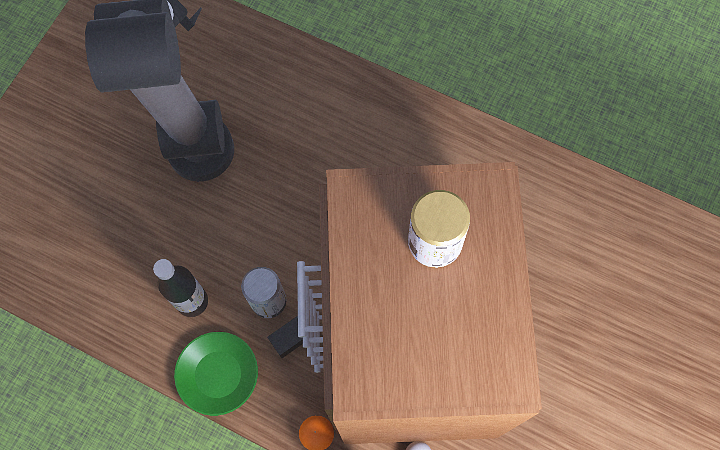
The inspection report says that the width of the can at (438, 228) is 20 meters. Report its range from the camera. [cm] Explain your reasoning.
20 meters can't be right, so I'll go by the picture.
True size ≈ 7.0 cm
Opposite edges: (410, 223), (466, 234)
Size in the image = √((466 − 410)² + (234 − 223)²) = 57 px
Focal length ≈ 880 px
Depth = focal length × true size ÷ size in the image = 880 × 7.0 ÷ 57 = 108.1 cm
